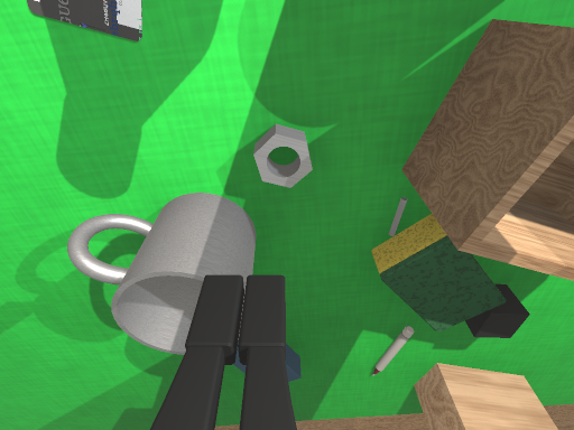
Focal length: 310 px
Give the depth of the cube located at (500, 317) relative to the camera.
0.252 m
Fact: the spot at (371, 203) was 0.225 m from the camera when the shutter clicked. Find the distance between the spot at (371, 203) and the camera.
0.225 m
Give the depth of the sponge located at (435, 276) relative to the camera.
0.223 m
